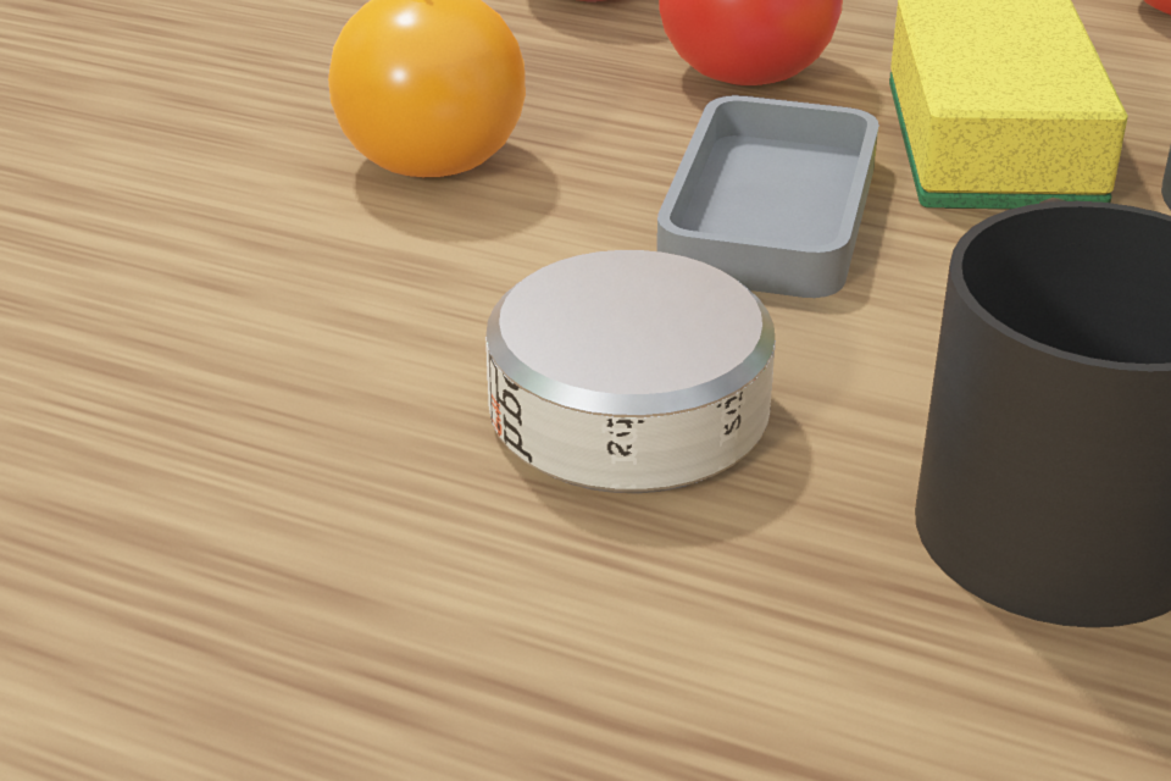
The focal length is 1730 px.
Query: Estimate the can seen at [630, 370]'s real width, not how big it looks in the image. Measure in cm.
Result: 8.2 centimetres
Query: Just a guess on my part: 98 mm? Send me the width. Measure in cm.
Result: 8.2 centimetres
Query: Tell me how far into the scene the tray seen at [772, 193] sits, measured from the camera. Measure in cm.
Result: 63.1 centimetres
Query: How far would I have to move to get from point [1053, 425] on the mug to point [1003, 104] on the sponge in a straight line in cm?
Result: 22.4 centimetres
